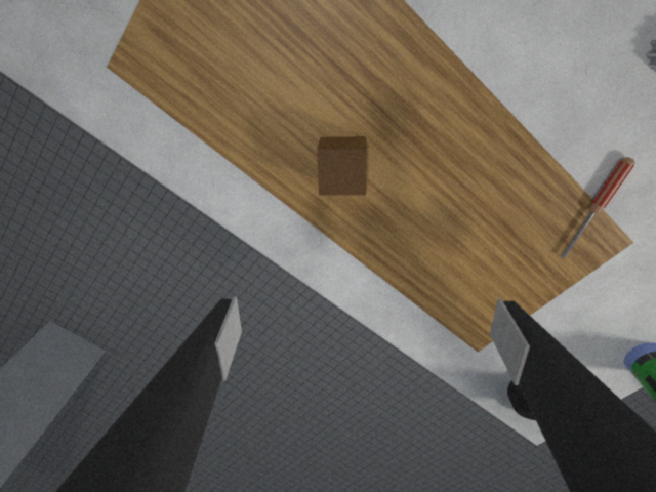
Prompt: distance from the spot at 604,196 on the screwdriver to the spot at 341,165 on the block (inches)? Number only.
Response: 10.8

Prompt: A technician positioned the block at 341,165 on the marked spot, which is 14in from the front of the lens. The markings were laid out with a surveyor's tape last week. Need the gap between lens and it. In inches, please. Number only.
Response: 14

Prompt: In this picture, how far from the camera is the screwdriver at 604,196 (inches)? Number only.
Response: 15.4

